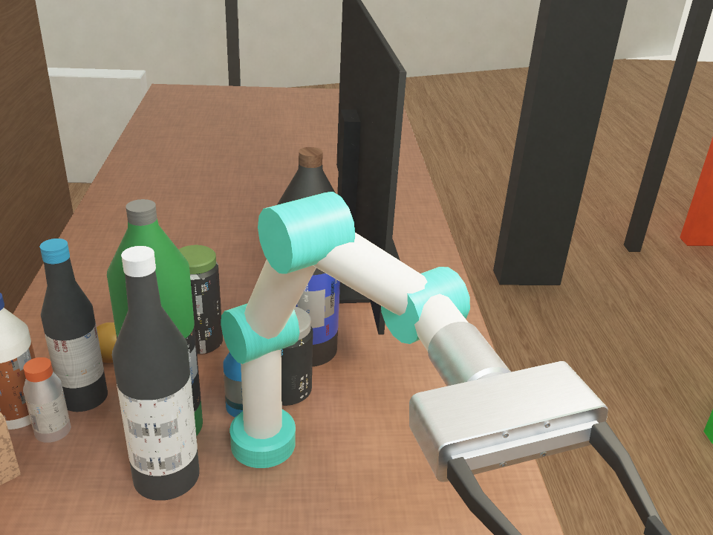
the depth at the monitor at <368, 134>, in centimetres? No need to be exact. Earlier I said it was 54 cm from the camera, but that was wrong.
Depth: 101 cm.
